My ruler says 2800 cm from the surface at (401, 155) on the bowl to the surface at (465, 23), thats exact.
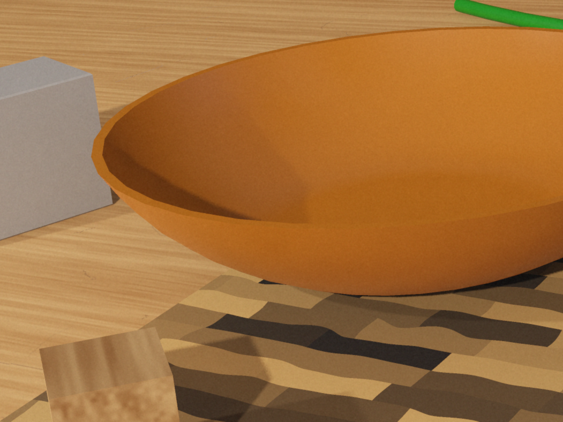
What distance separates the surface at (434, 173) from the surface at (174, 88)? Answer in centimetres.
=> 8 cm
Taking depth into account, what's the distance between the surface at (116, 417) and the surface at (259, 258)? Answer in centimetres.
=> 7 cm
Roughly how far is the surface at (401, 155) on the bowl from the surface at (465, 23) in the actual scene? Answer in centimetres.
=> About 18 cm, going by the photo. Is 2800 cm a typo?
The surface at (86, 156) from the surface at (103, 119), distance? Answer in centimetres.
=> 10 cm
